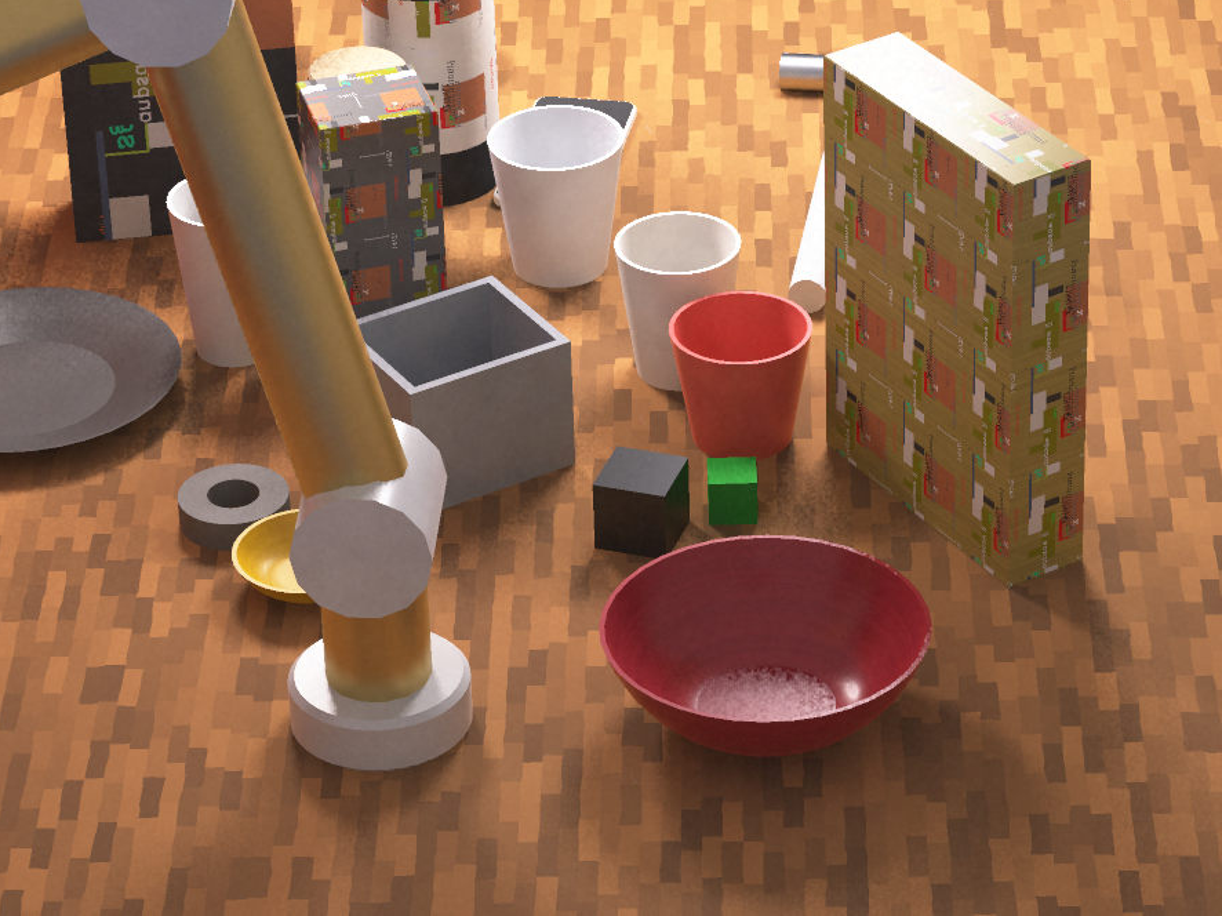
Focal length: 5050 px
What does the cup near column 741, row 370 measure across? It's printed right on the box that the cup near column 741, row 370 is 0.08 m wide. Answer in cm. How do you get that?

True size = 8.0 cm (given)
There's nothing to calculate: the width is 8.0 cm.
